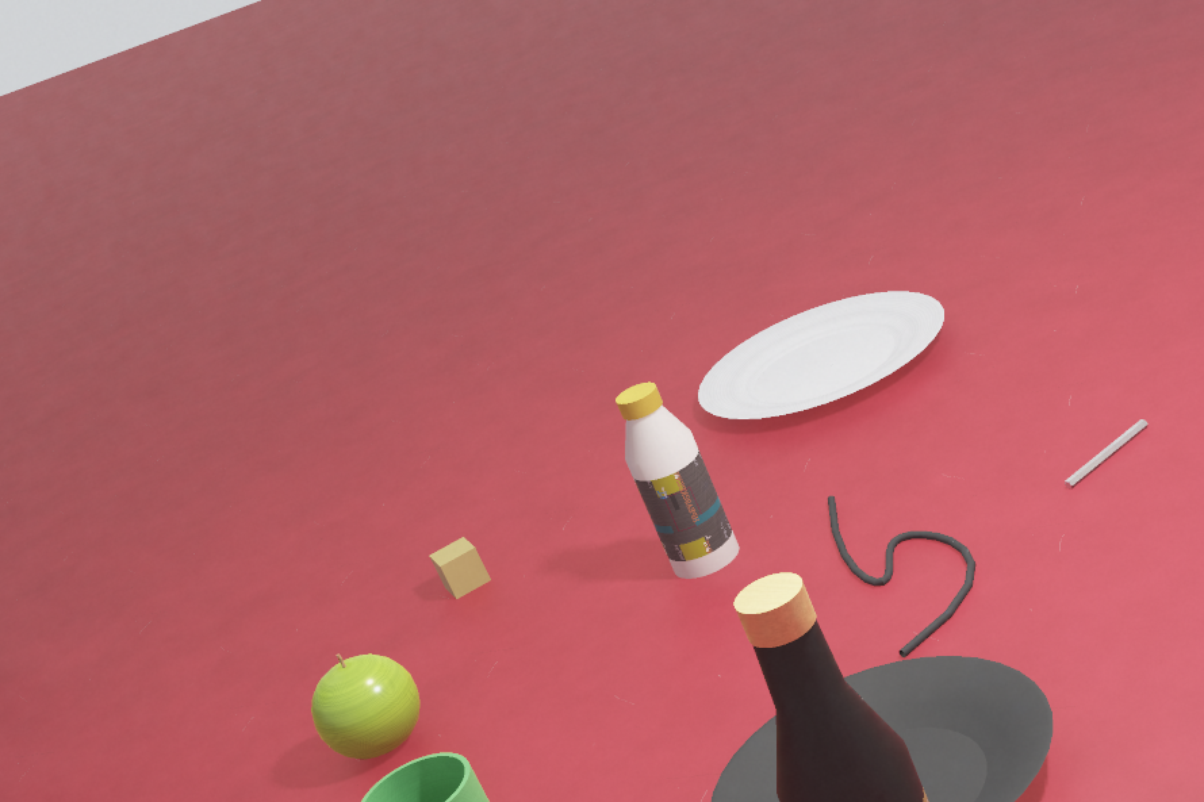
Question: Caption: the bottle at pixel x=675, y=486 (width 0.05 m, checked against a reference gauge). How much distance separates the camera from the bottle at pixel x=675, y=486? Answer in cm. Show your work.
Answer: Real size ≈ 5.0 cm (given)
Endpoints: (639, 493), (705, 465)
Apparent size = √((705 - 639)² + (493 - 465)²) = 72 px
Focal length ≈ 1870 px
Depth = focal length × real size / apparent size = 1870 × 5.0 / 72 = 129.9 cm
